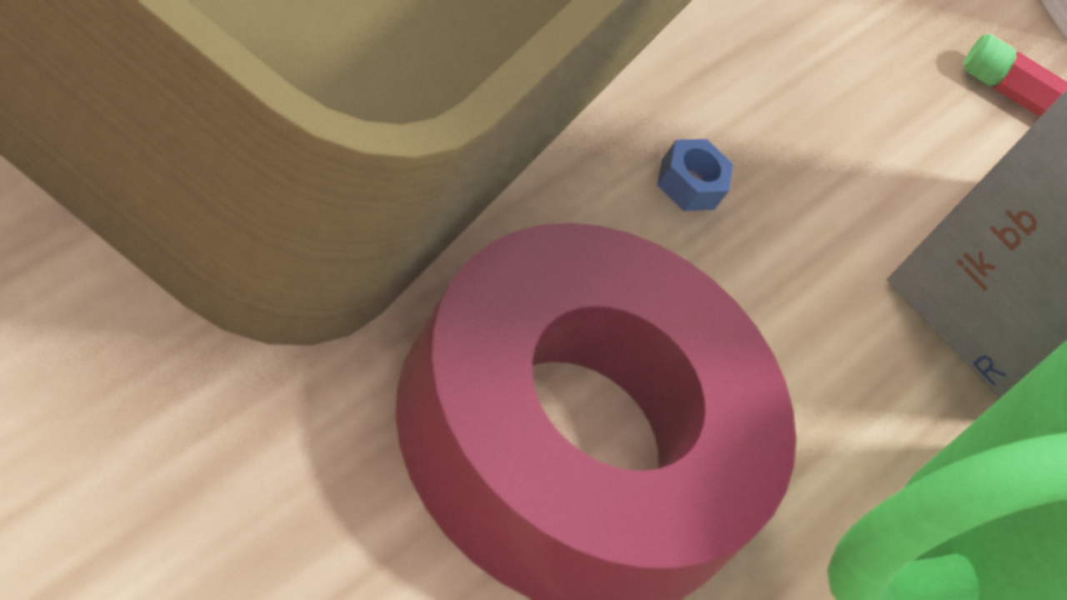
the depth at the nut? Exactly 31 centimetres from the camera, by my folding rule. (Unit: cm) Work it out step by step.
Distance from the camera: about 31.0 cm (your figure)
So the depth is 31.0 cm.
